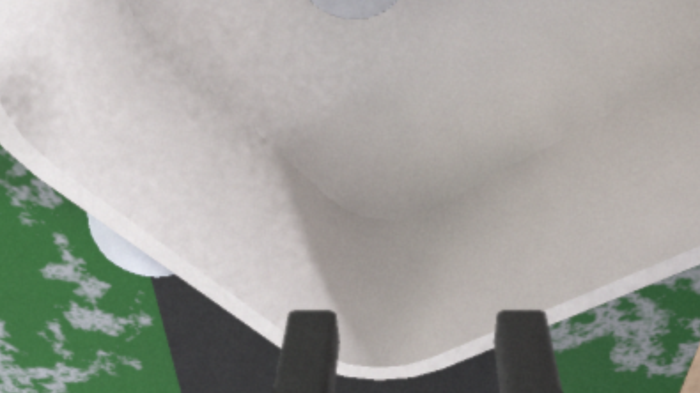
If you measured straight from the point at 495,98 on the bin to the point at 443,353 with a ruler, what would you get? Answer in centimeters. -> 10.4 cm
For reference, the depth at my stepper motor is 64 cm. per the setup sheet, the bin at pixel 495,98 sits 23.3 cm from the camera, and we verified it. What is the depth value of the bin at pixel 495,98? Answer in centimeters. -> 23.3 cm
